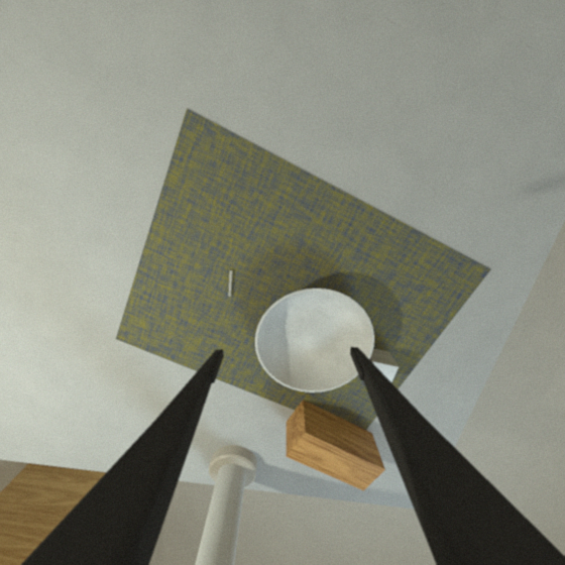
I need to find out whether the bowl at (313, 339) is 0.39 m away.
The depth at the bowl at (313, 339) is 0.406 m.
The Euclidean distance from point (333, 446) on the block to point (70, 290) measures 0.467 m.
